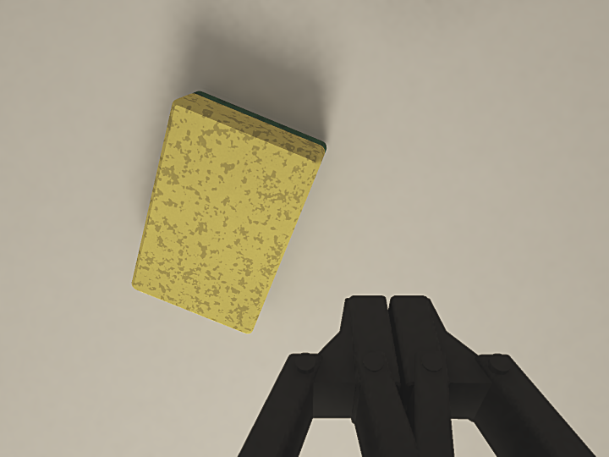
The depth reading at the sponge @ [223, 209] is 17.5 cm.
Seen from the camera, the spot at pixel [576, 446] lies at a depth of 8.5 cm.
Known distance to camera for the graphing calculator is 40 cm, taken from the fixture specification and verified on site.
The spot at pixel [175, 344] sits 24.1 cm from the camera.
